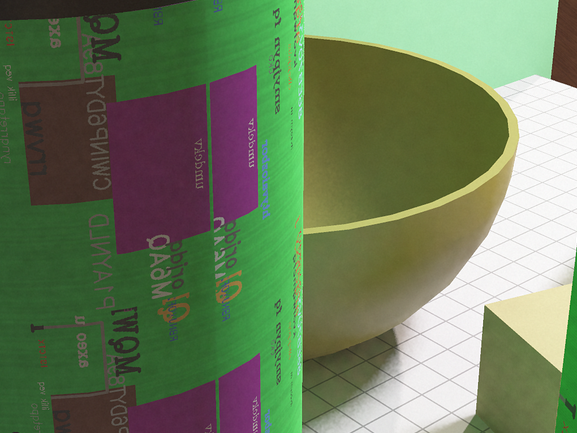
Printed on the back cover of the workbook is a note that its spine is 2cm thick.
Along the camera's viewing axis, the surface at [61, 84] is 18cm out.
